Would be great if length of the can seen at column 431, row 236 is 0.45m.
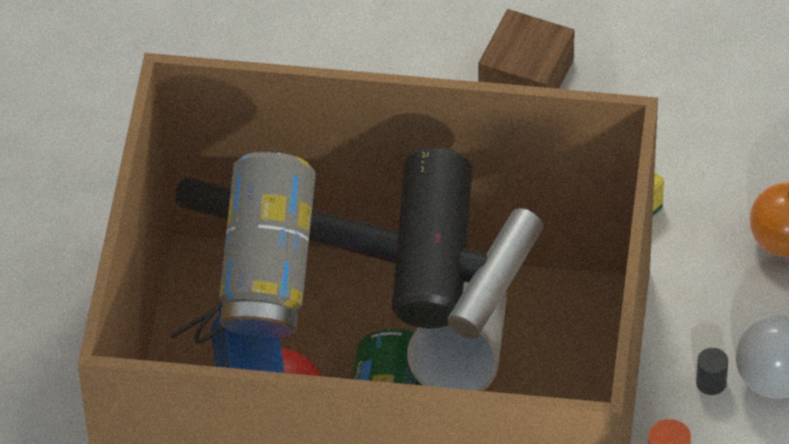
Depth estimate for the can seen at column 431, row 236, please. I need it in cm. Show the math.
Actual size ≈ 14.1 cm
Edge pixels: (425, 328), (440, 147)
Apparent size = sqrt((440 - 425)^2 + (328 - 147)^2) = 182 px
Focal length ≈ 4100 px
Depth = focal length * actual size / apparent size = 4100 * 14.1 / 182 = 317.6 cm
